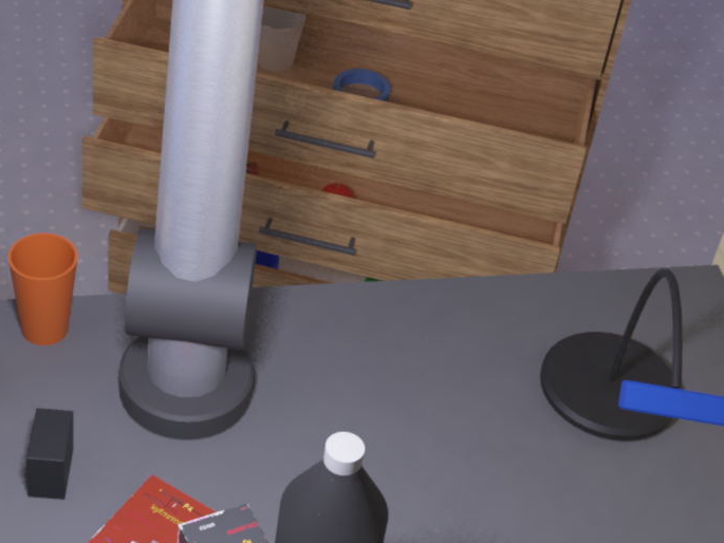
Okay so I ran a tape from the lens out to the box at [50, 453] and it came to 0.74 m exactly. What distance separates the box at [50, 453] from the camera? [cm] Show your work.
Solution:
Depth ≈ 74.0 cm (your figure)
So the depth is 74.0 cm.
